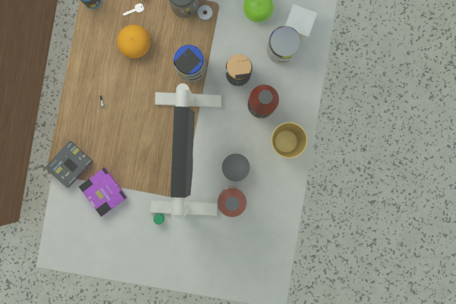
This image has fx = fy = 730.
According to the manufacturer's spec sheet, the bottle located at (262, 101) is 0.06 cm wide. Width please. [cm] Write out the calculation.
0.06 cm can't be right, so I'll go by the picture.
Distance from the camera ≈ 160.7 cm
Endpoints: (250, 95), (276, 108)
Size in the image = √((276 − 250)² + (108 − 95)²) = 29 px
Real size = distance from the camera × size in the image ÷ focal length = 160.7 × 29 ÷ 730 = 6.4 cm
